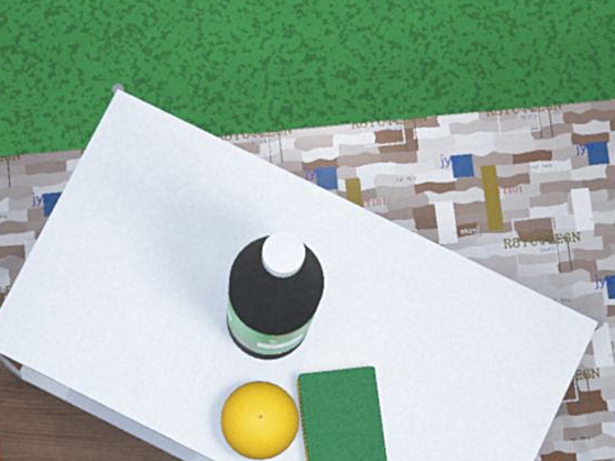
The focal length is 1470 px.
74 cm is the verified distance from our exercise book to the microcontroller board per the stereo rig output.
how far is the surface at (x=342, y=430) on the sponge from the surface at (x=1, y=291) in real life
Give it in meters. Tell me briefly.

I get 0.49 metres.

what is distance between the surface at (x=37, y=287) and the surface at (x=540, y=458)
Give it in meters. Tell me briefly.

It's about 0.59 metres.

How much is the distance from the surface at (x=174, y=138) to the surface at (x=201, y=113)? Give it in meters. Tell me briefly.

0.93 metres

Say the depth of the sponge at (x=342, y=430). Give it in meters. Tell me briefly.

1.29 metres from the camera.

